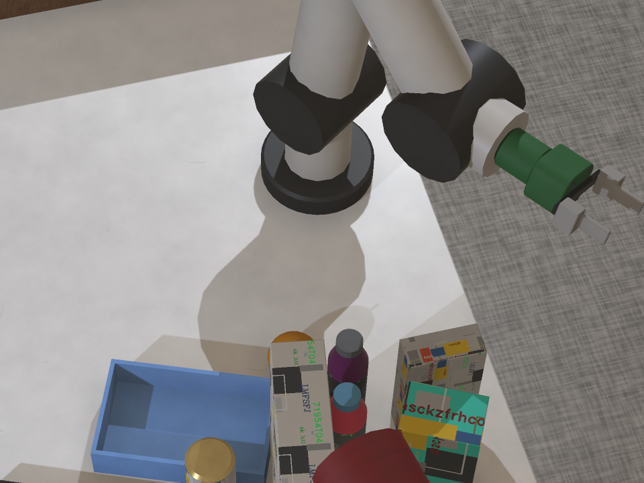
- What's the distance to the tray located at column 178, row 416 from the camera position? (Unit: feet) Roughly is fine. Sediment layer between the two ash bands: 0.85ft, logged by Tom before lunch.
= 7
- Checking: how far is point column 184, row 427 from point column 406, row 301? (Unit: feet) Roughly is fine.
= 1
